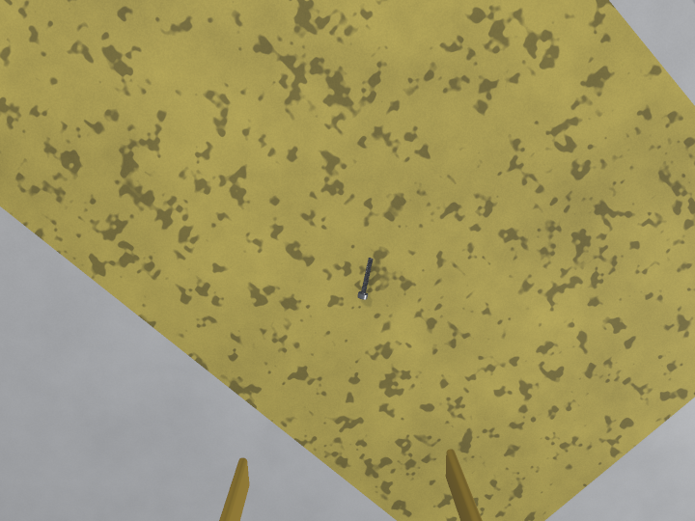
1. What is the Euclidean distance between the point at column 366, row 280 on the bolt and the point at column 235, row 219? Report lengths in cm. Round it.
About 8cm.
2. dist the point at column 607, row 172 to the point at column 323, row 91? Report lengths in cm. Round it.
About 16cm.
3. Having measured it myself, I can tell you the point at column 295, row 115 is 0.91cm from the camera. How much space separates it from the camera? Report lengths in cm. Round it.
0.91cm can't be right. It looks like about 23cm.
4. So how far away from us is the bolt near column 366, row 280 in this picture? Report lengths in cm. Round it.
About 25cm.
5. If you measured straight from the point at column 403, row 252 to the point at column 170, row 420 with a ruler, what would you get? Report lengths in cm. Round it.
About 18cm.
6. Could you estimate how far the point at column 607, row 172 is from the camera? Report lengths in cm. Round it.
About 24cm.
